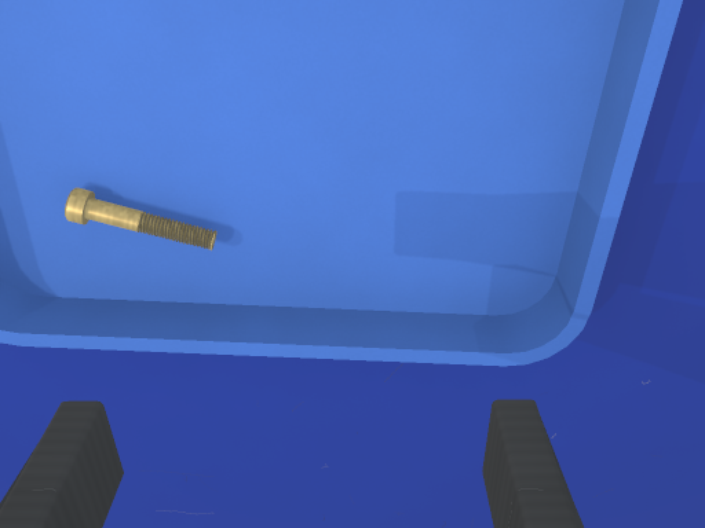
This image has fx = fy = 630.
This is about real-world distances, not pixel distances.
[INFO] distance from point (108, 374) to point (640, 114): 0.176 m
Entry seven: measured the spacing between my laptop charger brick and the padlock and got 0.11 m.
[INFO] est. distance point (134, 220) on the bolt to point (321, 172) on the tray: 0.052 m
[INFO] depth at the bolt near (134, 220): 0.167 m
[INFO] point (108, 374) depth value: 0.21 m
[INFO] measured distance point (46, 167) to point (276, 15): 0.075 m
